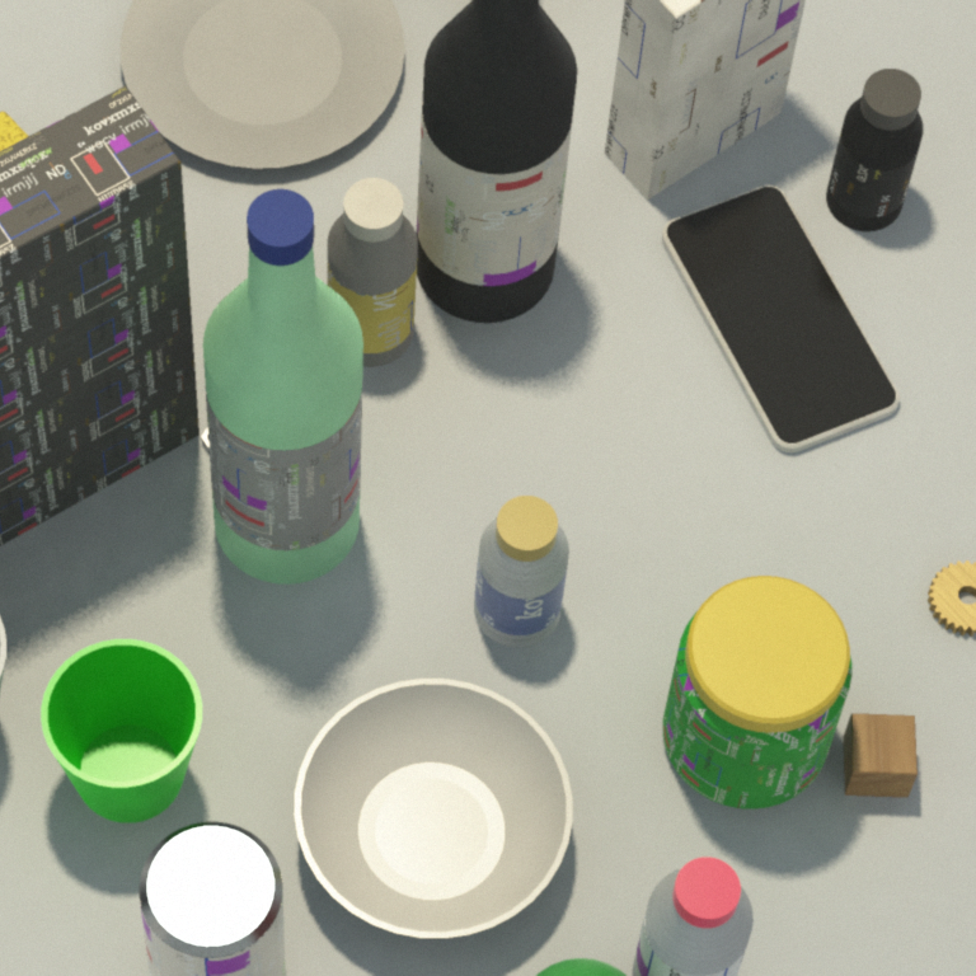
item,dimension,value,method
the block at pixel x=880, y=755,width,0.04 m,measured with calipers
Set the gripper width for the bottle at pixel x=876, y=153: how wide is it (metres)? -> Around 0.05 m.
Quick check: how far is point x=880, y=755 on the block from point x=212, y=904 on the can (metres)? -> Around 0.4 m.
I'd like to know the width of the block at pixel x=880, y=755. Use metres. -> 0.04 m.
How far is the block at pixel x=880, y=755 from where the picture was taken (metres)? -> Around 1.94 m.
